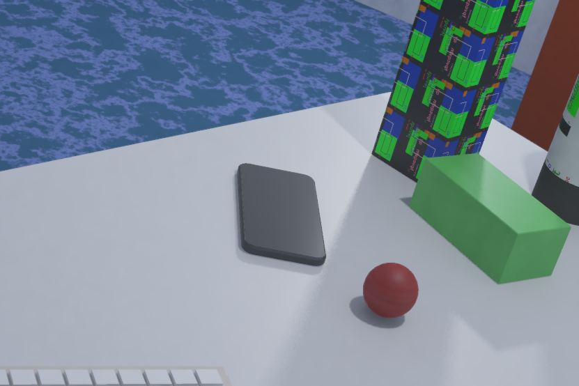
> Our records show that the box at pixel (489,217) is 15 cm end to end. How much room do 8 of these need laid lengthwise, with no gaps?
120 cm
